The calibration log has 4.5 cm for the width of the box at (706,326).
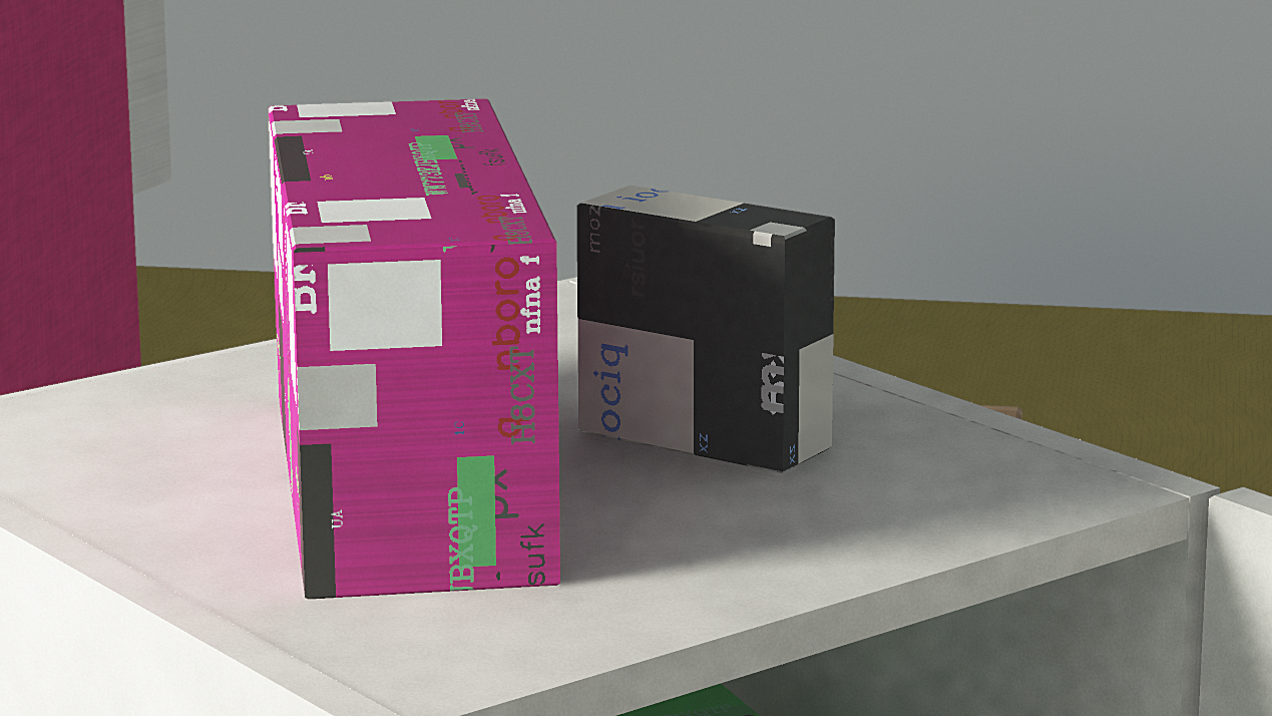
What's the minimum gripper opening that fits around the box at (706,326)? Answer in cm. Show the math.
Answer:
True size ≈ 4.5 cm, as given
No estimate is needed, so the answer is 4.5 cm.
